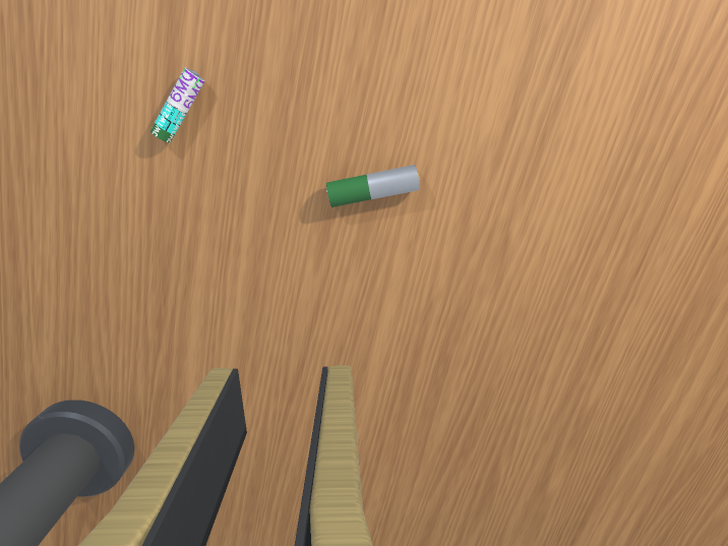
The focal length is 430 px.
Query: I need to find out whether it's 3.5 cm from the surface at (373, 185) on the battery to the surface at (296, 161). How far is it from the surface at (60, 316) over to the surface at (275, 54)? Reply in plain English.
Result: Taking depth into account, the surface at (60, 316) and the surface at (275, 54) are 27.1 cm apart.
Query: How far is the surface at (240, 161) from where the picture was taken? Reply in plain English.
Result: The depth at the surface at (240, 161) is 31.3 cm.
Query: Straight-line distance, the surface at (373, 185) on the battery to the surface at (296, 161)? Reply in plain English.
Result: The distance from the surface at (373, 185) on the battery to the surface at (296, 161) is 6.1 cm.
